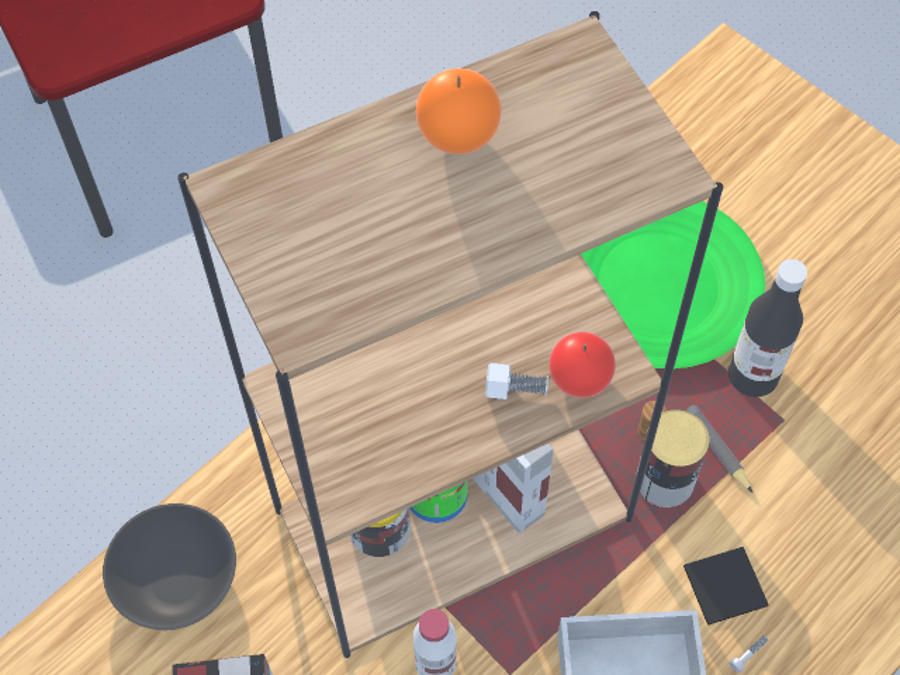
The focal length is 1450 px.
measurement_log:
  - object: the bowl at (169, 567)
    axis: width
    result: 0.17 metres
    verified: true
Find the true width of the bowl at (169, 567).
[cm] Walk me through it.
Actual size = 17.0 cm (your figure)
There's nothing to calculate: the width is 17.0 cm.
